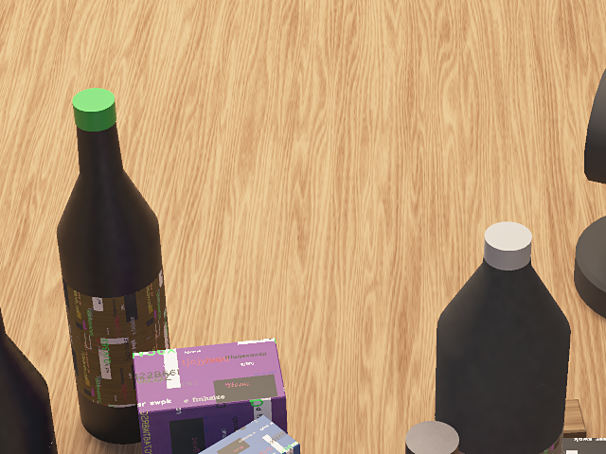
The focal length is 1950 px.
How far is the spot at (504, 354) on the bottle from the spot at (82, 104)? Roughly 36 centimetres
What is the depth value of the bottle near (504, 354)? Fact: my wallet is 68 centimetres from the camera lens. Roughly 124 centimetres
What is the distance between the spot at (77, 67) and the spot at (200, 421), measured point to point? Roughly 72 centimetres
